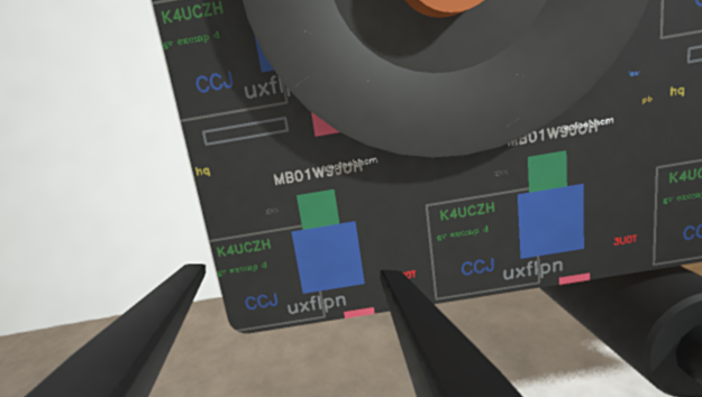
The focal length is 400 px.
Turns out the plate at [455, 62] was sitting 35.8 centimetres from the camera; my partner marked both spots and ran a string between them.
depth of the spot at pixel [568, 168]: 40.8 centimetres
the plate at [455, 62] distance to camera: 35.8 centimetres
